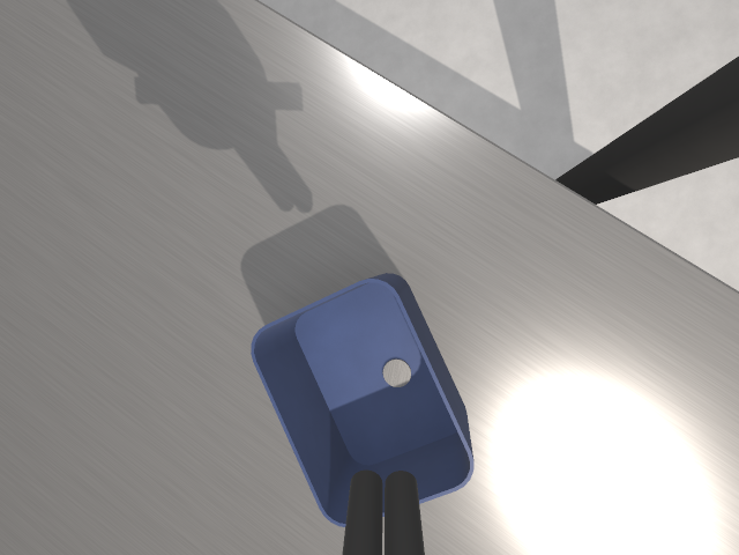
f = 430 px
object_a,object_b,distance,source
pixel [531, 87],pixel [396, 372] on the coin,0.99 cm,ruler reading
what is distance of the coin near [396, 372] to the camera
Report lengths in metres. approximately 0.342 m
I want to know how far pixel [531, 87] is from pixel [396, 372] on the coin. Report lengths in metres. It looks closer to 0.995 m, so I'd double-check that 0.99 cm.
